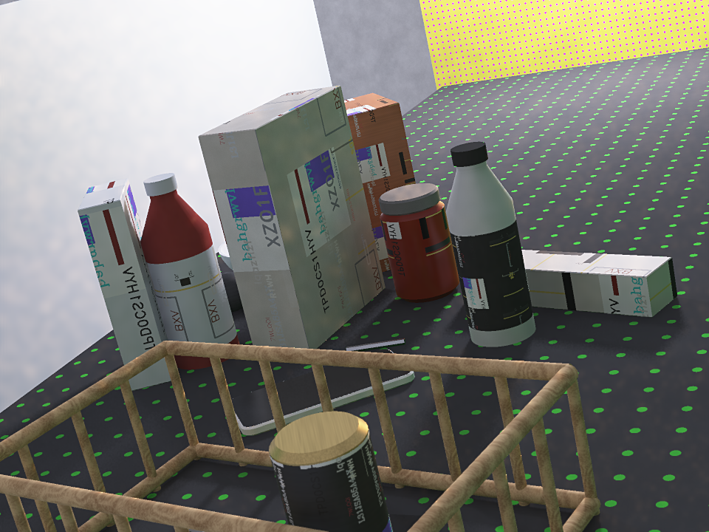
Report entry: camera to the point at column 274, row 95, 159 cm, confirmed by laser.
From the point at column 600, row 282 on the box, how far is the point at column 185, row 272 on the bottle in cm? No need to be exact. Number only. 28
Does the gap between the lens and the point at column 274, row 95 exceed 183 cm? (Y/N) N
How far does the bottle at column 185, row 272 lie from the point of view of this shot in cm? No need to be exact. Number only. 78
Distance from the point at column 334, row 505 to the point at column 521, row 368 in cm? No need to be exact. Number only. 13
